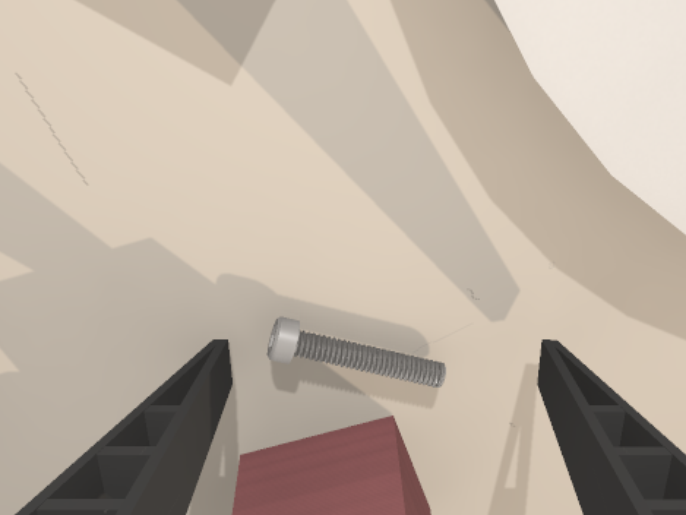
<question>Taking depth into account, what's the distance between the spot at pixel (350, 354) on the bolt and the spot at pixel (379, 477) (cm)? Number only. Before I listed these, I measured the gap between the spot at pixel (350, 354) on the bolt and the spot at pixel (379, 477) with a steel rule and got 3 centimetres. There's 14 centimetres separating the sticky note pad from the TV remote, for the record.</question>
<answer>3</answer>
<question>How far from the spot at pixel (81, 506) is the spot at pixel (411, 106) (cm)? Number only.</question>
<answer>8.1</answer>
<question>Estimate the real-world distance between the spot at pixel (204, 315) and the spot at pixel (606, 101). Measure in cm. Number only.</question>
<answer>8.9</answer>
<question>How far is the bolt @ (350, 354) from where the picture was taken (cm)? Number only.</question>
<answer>13.3</answer>
